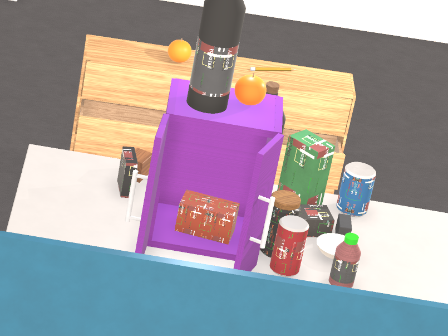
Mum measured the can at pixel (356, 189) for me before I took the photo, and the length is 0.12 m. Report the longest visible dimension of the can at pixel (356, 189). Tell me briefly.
The true length of the can at pixel (356, 189), not its pixel size, is 0.12 m.
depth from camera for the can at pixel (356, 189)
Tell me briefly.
The depth of the can at pixel (356, 189) is 4.13 m.
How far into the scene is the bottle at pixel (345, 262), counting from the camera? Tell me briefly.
In camera coordinates, the bottle at pixel (345, 262) has a depth of 3.86 m.
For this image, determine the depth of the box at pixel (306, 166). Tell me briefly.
The box at pixel (306, 166) has a depth from the camera of 4.06 m.
